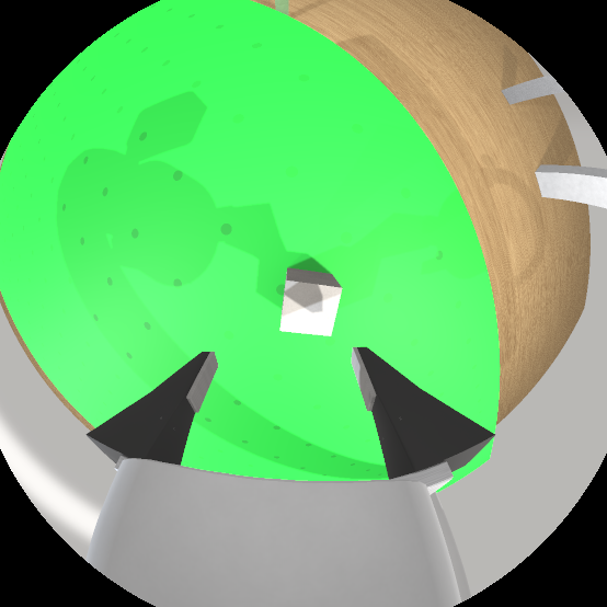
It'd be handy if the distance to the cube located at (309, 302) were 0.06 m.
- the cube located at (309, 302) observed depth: 0.12 m
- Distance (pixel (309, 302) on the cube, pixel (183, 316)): 0.11 m
